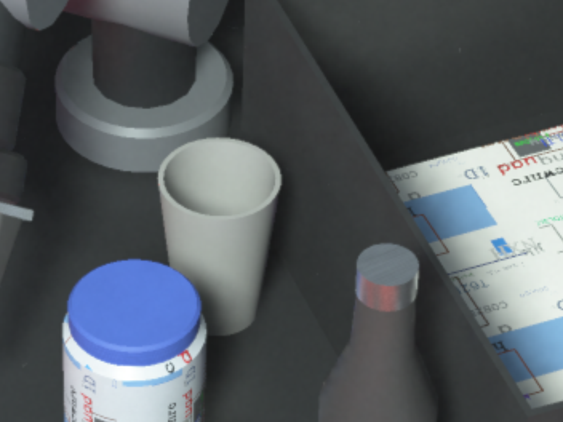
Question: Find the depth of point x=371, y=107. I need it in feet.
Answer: I'd say 6.6 feet.

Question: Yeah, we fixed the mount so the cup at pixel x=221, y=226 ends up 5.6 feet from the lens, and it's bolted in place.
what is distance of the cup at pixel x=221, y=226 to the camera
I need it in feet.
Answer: From what you told me, 5.6 feet.

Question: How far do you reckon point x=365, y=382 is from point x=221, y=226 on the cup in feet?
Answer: 0.7 feet

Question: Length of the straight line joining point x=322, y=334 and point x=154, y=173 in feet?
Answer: 0.5 feet

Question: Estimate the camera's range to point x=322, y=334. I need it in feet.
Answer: 5.8 feet from the camera.

